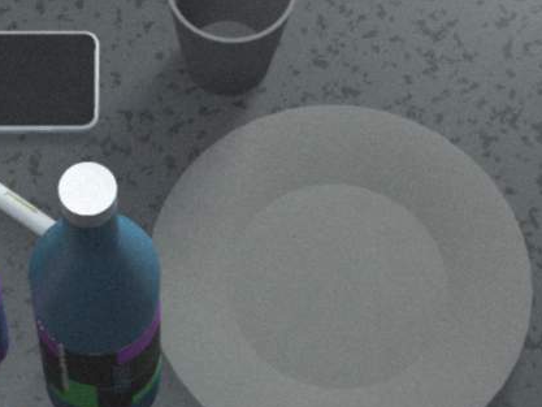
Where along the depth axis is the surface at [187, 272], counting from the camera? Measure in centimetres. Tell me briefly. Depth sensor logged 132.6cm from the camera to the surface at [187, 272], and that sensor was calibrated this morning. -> The scene depth at the surface at [187, 272] is 132.6 centimeters.
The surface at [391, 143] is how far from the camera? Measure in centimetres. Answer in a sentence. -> The range from the camera to the surface at [391, 143] is 137.1 centimeters.
